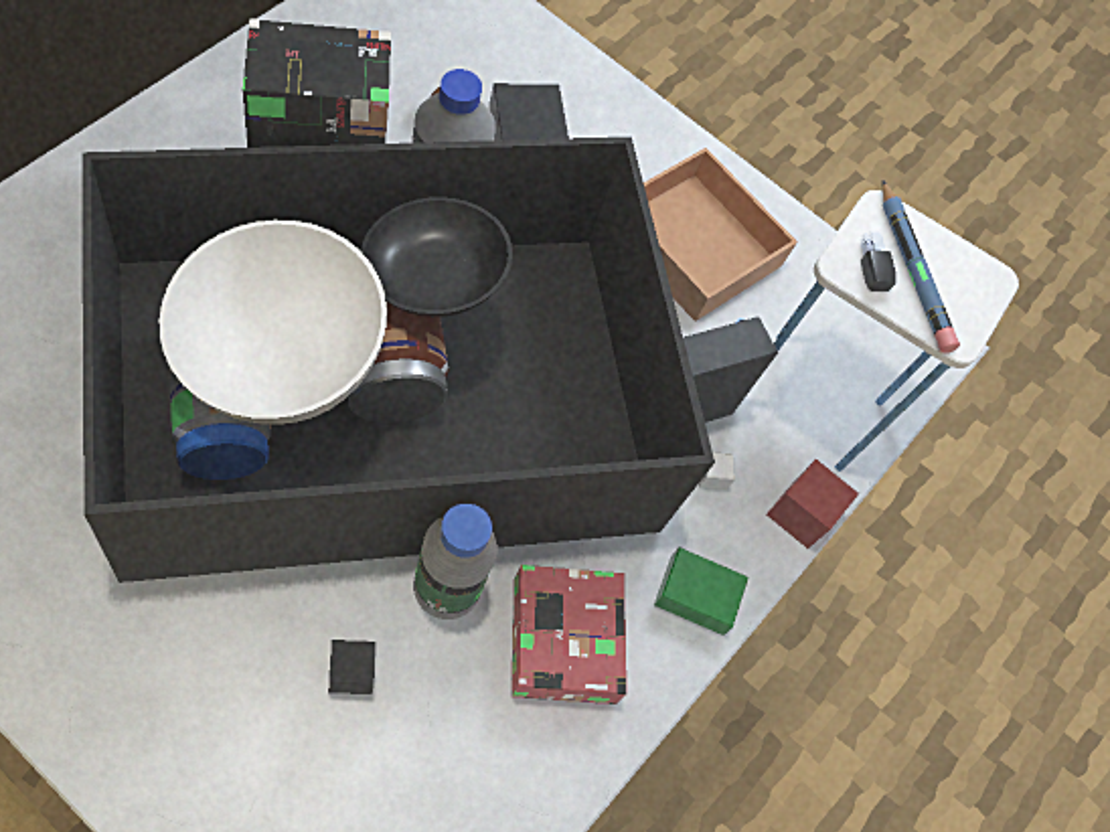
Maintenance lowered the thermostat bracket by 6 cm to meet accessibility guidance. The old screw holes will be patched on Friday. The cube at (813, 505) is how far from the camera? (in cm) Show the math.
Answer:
True size ≈ 5.3 cm
Edge pixels: (788, 533), (836, 475)
Apparent size = sqrt((836 - 788)^2 + (533 - 475)^2) = 75 px
Focal length ≈ 1090 px
Distance from the camera = focal length * true size / apparent size = 1090 * 5.3 / 75 = 77.0 cm
